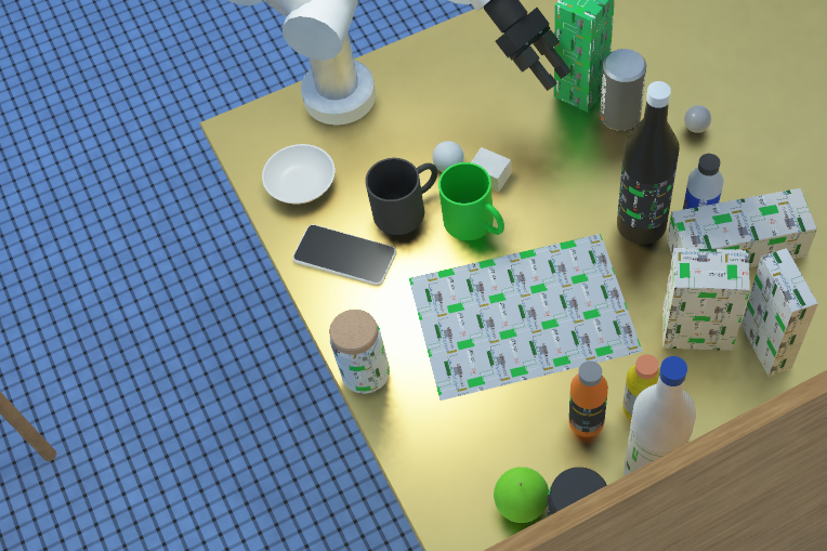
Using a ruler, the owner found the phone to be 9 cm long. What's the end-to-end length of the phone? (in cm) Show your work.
True size = 9.0 cm (from the question)
Answer: 9.0 cm
